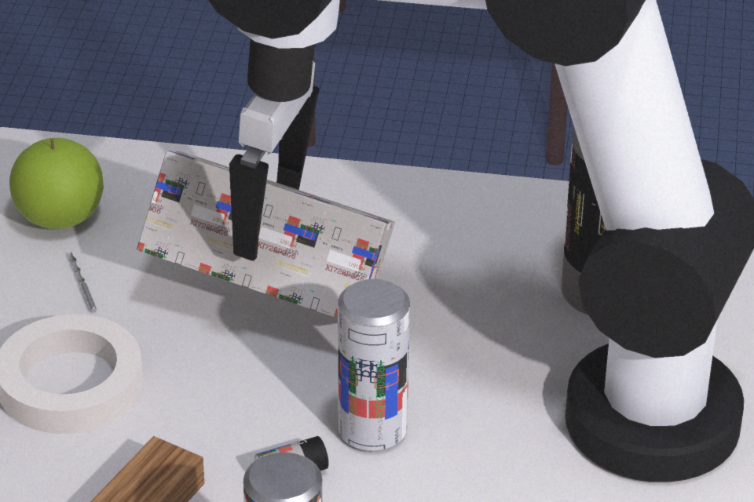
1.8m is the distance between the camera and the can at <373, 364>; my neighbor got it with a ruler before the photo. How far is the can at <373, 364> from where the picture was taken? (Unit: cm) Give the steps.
Distance from the camera ≈ 180.0 cm (your figure)
There's nothing to calculate: the depth is 180.0 cm.
